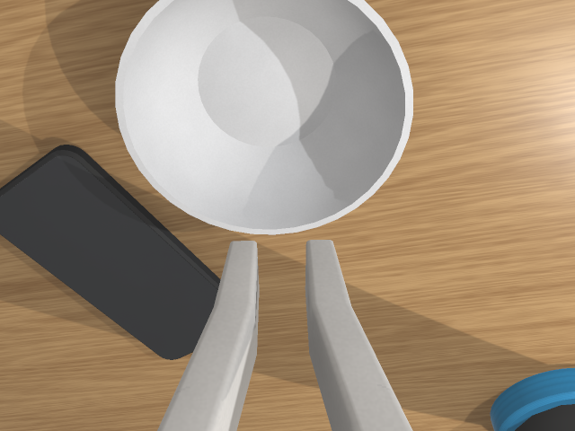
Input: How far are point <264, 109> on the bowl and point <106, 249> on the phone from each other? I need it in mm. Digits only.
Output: 116
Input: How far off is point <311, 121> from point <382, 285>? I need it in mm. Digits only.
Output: 115
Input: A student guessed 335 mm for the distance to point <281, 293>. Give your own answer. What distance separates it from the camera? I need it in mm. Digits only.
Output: 312
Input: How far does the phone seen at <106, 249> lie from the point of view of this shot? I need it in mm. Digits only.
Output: 282
